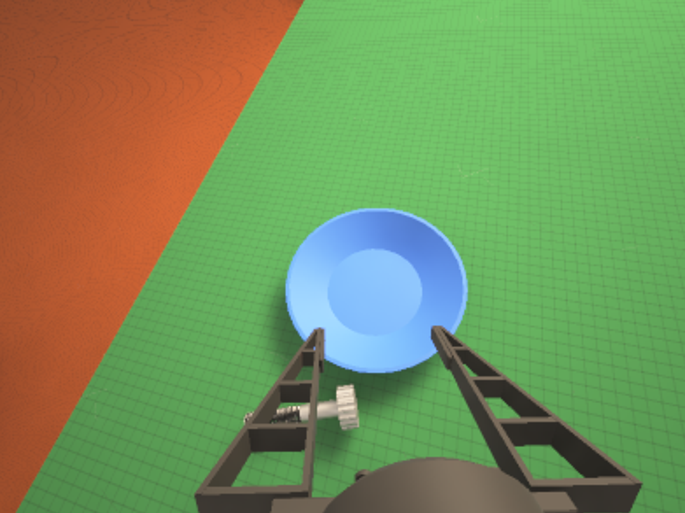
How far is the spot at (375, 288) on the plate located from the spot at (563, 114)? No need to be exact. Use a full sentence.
Measured point to point, the spot at (375, 288) on the plate and the spot at (563, 114) are 11 inches apart.

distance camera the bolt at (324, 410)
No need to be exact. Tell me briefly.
The camera depth at the bolt at (324, 410) is 9 inches.

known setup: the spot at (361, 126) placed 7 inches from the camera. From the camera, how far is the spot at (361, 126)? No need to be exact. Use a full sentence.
In camera coordinates, the spot at (361, 126) has a depth of 7 inches.

